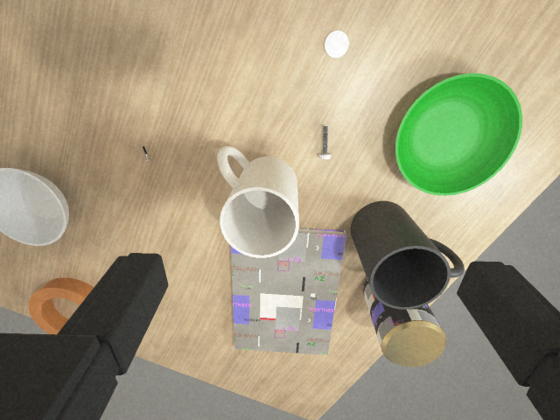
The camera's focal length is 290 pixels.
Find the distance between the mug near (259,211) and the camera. around 377 millimetres
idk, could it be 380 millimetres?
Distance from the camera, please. around 377 millimetres
